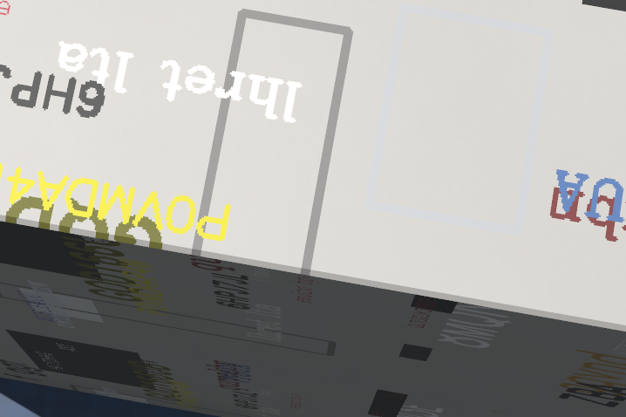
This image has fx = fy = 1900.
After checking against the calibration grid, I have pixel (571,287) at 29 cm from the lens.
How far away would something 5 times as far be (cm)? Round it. 145 cm.
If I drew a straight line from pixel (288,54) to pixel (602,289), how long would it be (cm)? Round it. Approximately 6 cm.
